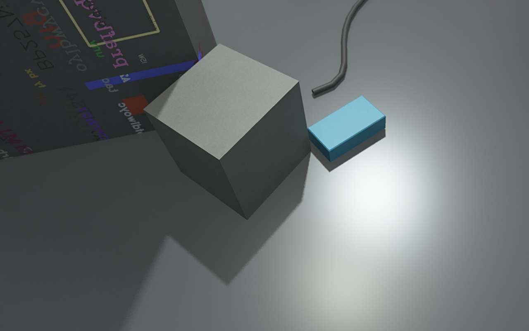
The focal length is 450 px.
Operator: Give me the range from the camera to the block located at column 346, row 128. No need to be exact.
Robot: About 23 cm from the camera.
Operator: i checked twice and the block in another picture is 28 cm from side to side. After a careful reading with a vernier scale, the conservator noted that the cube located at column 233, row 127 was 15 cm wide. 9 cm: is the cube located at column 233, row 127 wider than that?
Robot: Yes.
